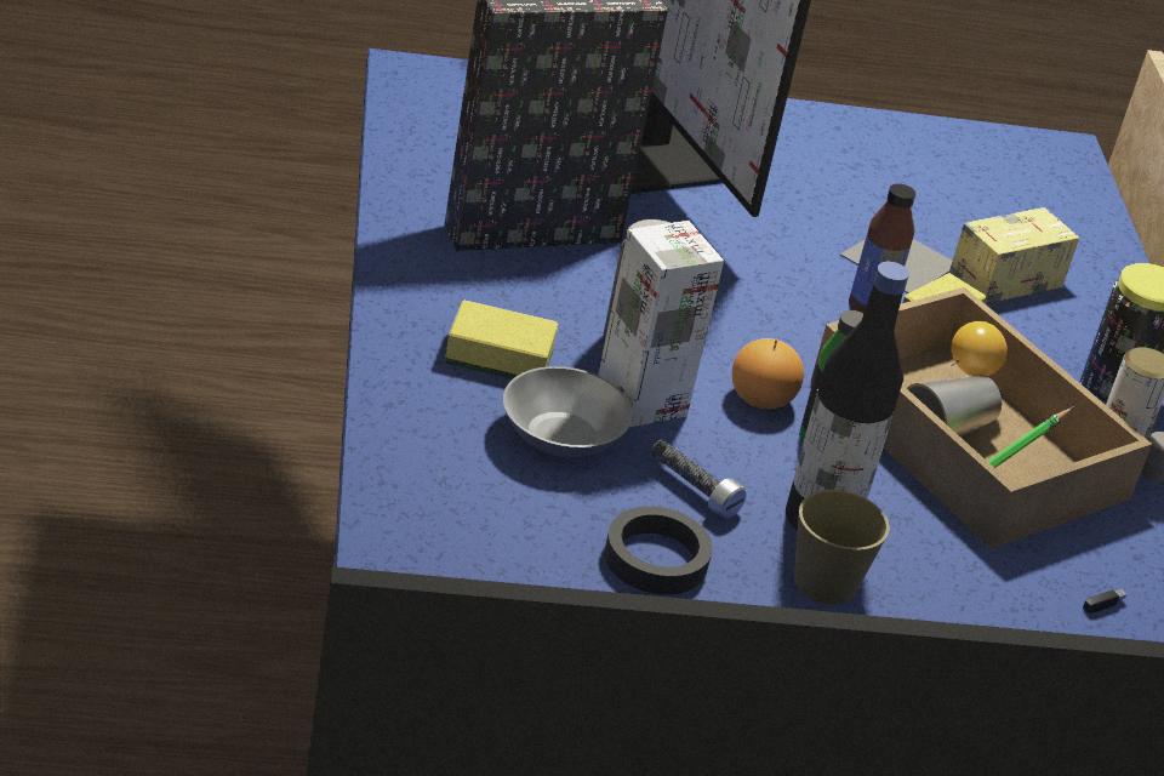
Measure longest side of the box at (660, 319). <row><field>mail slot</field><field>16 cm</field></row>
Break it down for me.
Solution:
Distance ≈ 235.9 cm
Endpoints: (638, 425), (680, 222)
Size in the image = √((680 - 638)² + (425 - 222)²) = 207 px
Focal length ≈ 2310 px
Real size = distance × size in the image / focal length = 235.9 × 207 / 2310 = 21.1 cm
